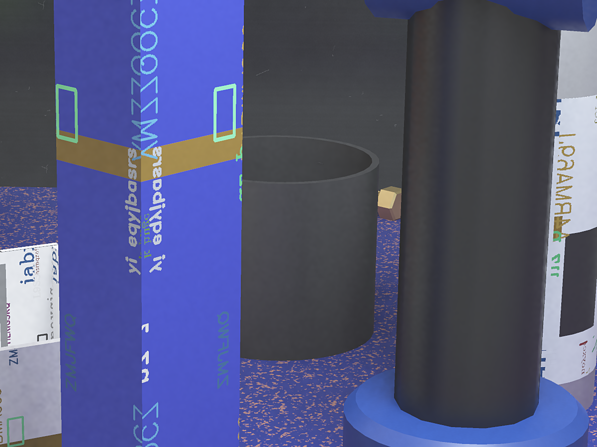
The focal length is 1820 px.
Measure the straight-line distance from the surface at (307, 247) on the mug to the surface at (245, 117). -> Roughly 49 centimeters.
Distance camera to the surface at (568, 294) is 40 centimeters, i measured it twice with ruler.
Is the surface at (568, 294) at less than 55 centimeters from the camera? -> Yes.
